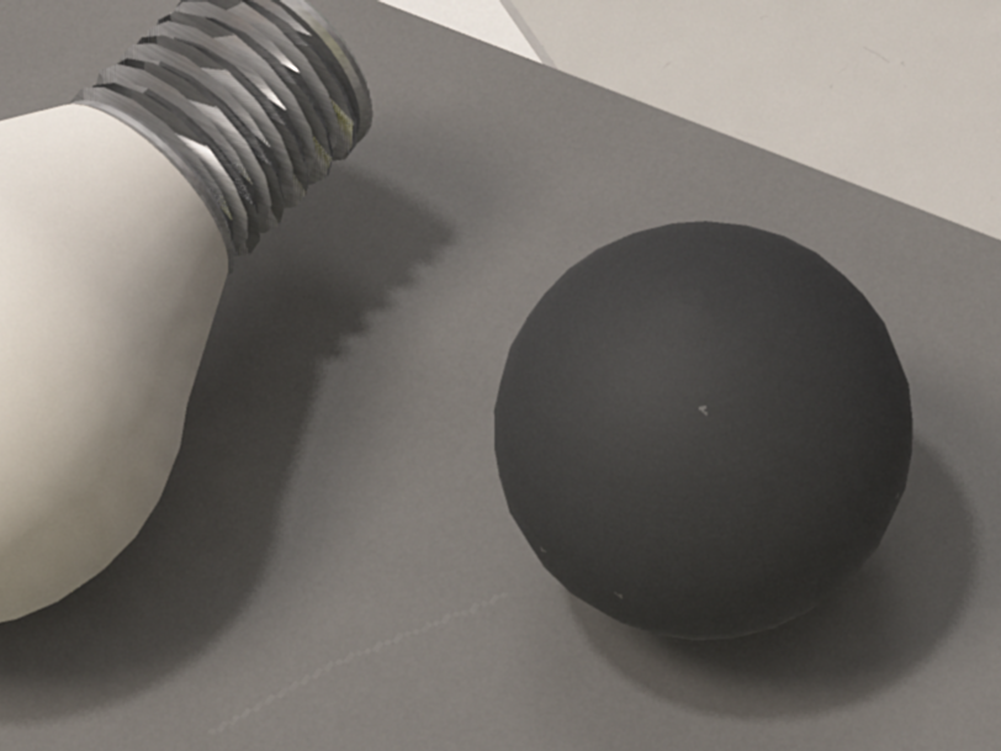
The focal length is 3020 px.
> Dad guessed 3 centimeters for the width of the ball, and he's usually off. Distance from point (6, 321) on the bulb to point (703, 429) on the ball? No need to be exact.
7 centimeters.
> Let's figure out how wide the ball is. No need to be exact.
4 centimeters.
